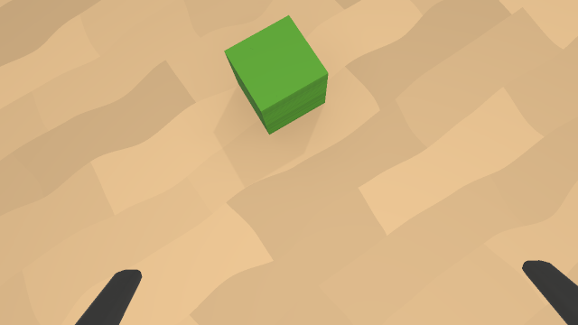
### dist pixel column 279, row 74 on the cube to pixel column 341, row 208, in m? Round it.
About 0.07 meters

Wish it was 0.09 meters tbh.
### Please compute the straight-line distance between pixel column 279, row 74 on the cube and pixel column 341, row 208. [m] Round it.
About 0.07 meters

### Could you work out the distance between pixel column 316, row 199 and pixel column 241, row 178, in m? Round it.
About 0.04 meters

